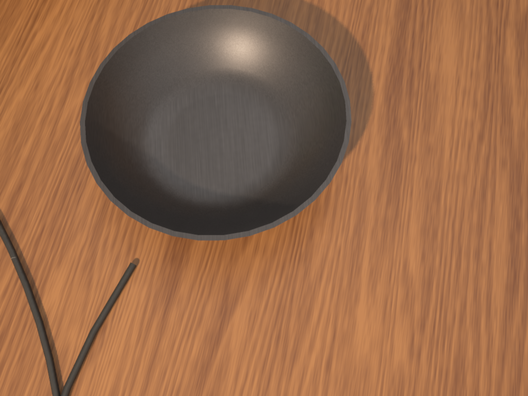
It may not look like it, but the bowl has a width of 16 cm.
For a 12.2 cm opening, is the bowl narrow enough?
No
